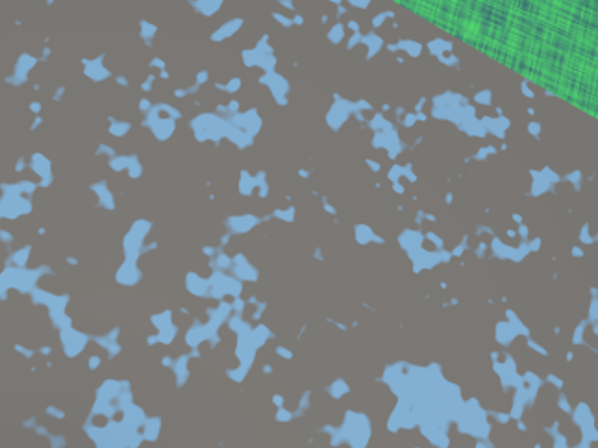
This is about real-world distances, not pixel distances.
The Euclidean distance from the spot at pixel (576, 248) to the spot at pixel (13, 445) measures 0.152 metres.
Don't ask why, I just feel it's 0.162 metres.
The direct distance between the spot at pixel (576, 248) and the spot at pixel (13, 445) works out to 0.152 metres.
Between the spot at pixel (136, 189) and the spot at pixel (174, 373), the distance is 0.047 metres.
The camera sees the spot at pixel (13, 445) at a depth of 0.211 metres.
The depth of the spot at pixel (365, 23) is 0.271 metres.
